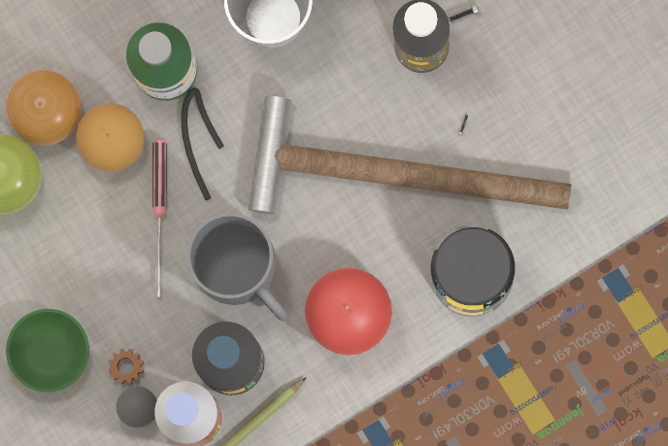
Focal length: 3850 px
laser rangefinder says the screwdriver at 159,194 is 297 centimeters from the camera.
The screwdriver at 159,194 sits 297 centimeters from the camera.
